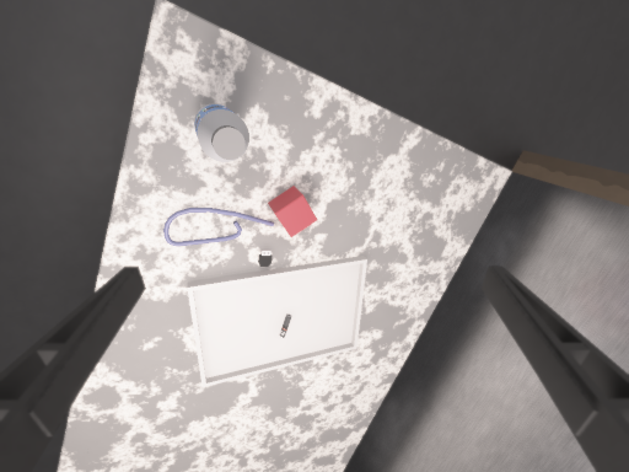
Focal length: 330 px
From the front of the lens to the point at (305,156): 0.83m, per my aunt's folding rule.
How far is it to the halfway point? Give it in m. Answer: 0.415 m
